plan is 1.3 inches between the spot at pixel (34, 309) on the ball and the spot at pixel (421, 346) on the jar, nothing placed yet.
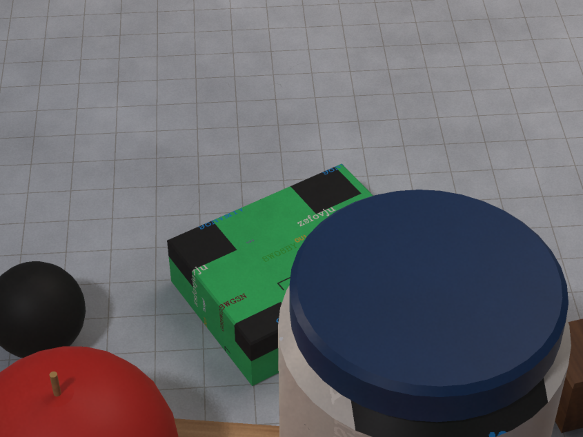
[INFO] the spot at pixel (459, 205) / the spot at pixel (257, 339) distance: 5.5 inches
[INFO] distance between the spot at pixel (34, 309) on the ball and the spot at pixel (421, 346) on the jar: 8 inches
